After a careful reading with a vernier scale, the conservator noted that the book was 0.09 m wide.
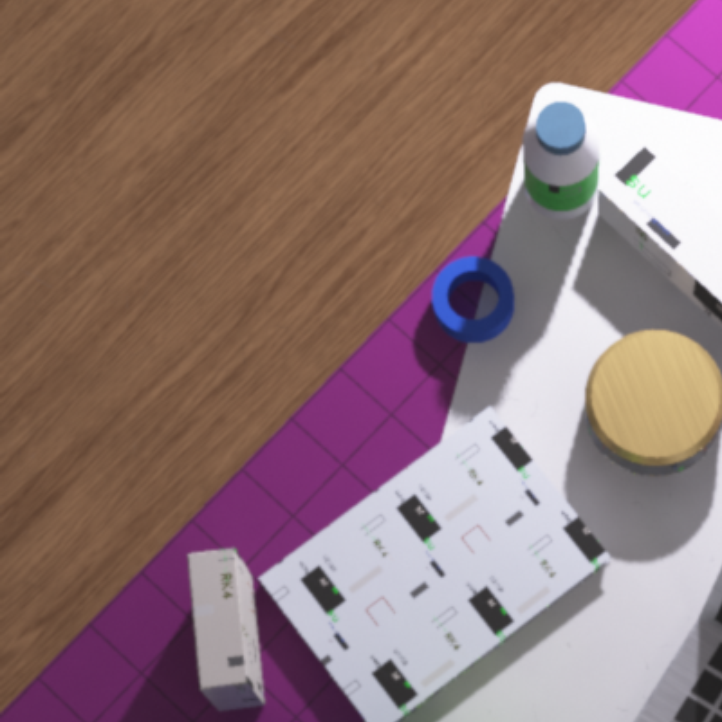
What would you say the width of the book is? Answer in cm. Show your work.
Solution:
Real size ≈ 9.0 cm (as stated)
No estimate is needed, so the answer is 9.0 cm.
